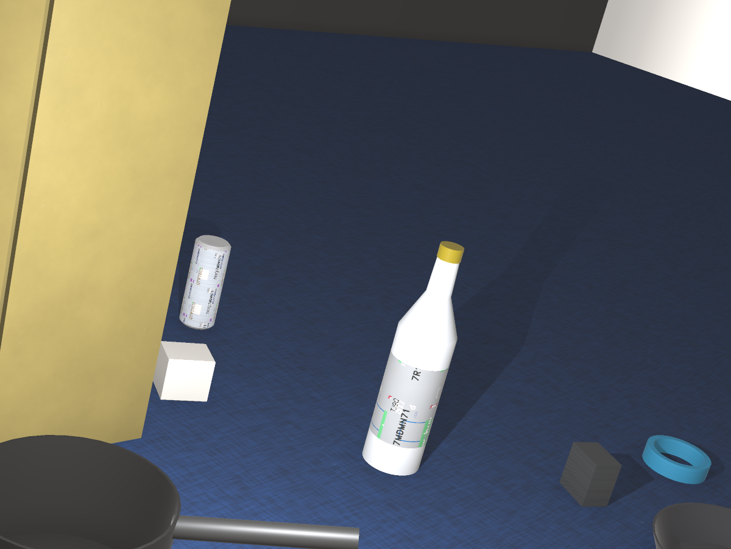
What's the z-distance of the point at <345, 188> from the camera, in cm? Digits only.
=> 265.4
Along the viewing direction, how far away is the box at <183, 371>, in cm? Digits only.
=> 151.5
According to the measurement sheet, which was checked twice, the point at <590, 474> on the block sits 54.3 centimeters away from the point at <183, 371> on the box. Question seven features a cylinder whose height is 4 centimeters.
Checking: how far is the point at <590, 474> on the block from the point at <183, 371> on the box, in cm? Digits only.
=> 54.3
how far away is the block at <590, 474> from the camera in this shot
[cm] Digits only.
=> 152.2
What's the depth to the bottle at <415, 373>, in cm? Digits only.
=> 144.1
